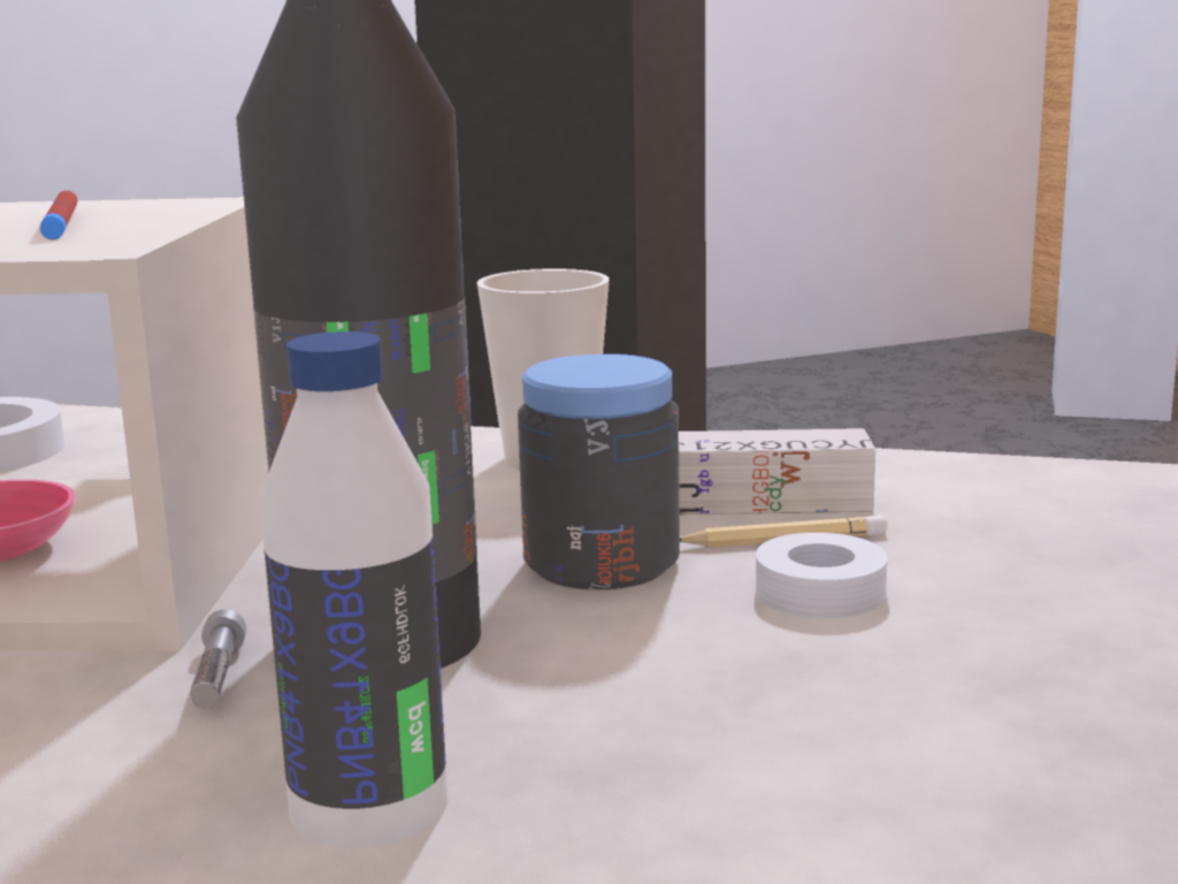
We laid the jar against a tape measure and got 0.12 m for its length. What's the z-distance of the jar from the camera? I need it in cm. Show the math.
True size = 12.0 cm (your figure)
Endpoints: (597, 354), (600, 589)
Apparent size = sqrt((600 - 597)**2 + (589 - 354)**2) = 235 px
Focal length ~ 1450 px
Depth = focal length * true size / apparent size = 1450 * 12.0 / 235 = 74.0 cm
